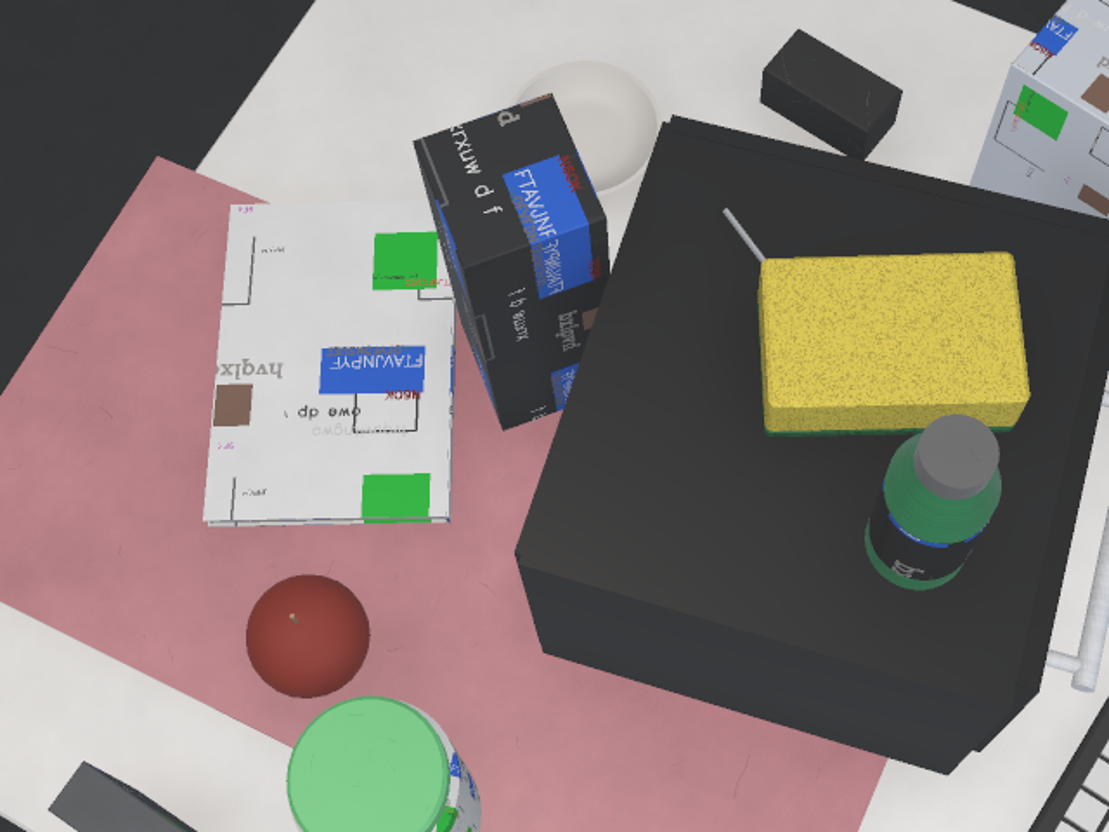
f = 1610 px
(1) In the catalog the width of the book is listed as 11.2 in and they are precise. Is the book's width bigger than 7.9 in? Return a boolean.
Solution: true
